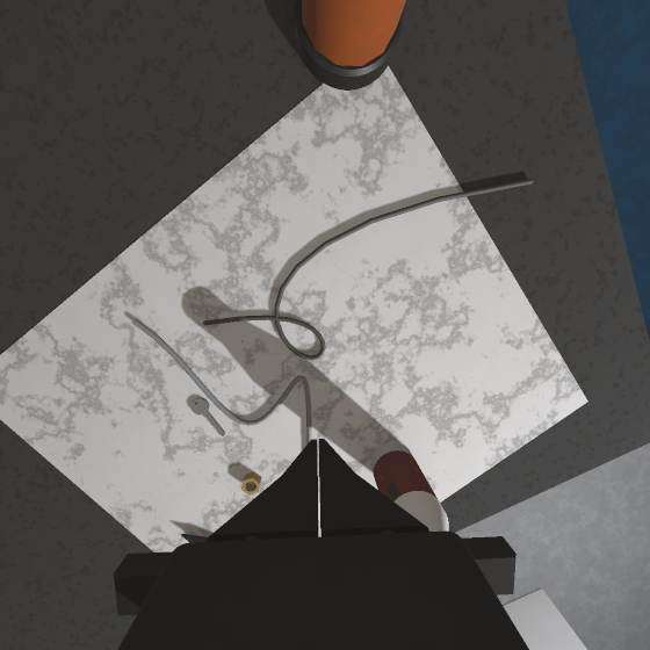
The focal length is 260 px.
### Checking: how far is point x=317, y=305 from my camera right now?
0.274 meters

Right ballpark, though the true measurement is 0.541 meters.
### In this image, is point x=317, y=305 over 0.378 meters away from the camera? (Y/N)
Y

